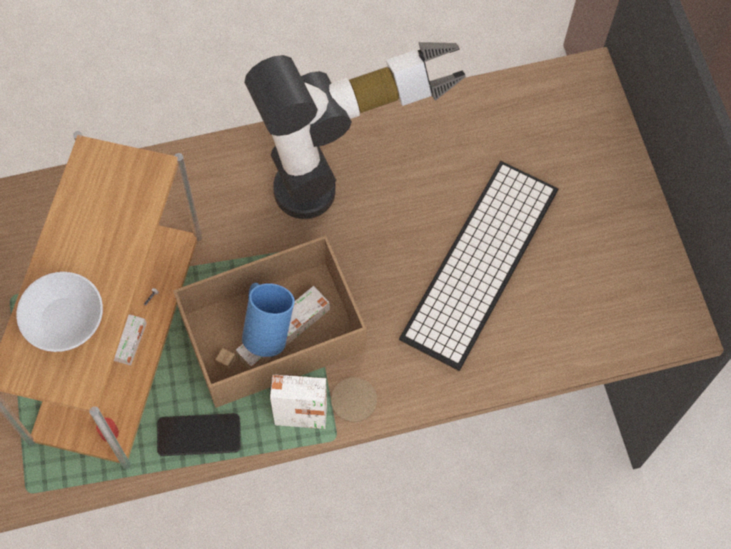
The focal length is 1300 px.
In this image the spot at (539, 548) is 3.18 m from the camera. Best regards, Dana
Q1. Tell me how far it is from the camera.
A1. 3.18 m

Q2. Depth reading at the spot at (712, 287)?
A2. 2.46 m

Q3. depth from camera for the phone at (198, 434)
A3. 2.38 m

